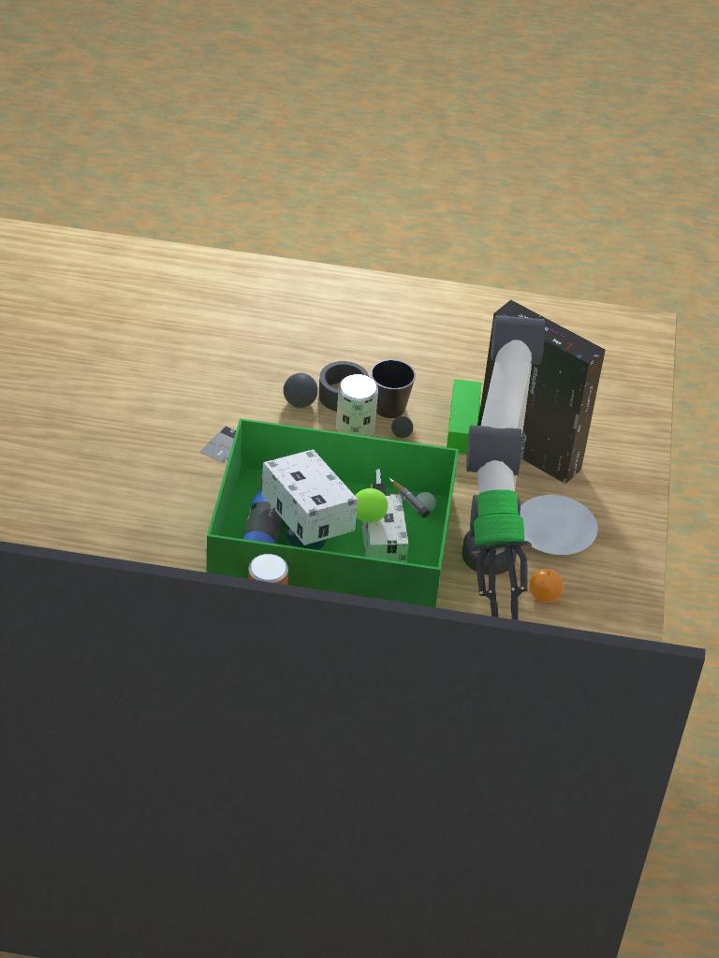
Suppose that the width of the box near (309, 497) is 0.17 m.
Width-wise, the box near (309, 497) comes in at 0.17 m.
